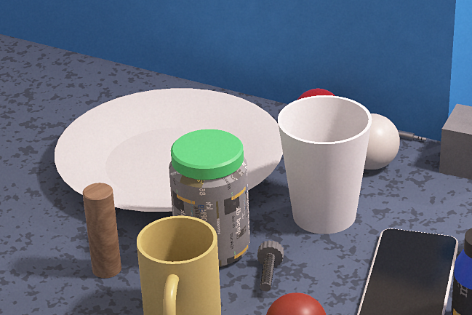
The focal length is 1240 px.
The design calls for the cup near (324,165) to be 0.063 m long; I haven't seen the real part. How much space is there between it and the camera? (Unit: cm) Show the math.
Actual size ≈ 12.9 cm
Opposite edges: (306, 230), (328, 95)
Apparent size = √((328 - 306)² + (230 - 95)²) = 137 px
Distance from the camera = focal length · actual size / apparent size = 1240 · 12.9 / 137 = 116.8 cm
